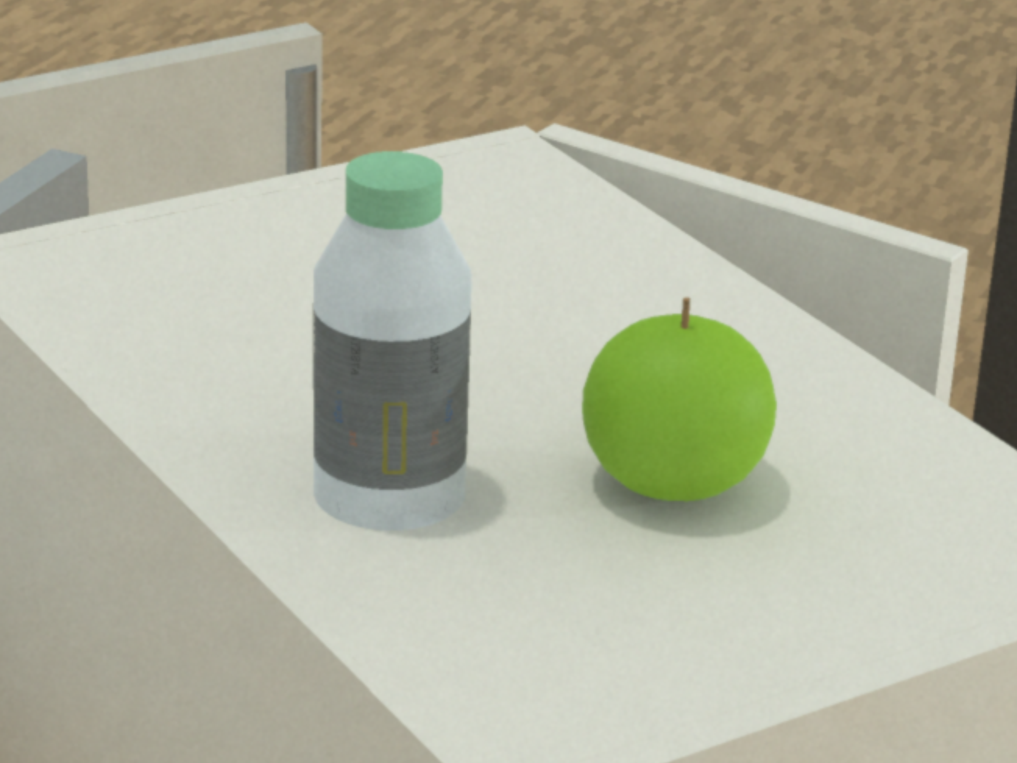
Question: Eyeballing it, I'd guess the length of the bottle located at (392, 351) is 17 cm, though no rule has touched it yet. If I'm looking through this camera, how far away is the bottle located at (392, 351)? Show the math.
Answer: Physical size ≈ 12.1 cm
Edges: (393, 152), (393, 529)
Size in the image = 529 - 152 = 377 px
Focal length ≈ 2810 px
Distance = focal length × physical size / size in the image = 2810 × 12.1 / 377 = 90.2 cm
